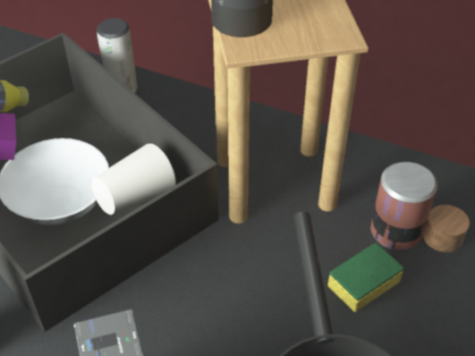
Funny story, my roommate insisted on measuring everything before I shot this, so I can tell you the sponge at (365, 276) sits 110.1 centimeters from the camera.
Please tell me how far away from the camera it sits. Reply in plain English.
Measured from the camera, the sponge at (365, 276) is 110.1 centimeters away.

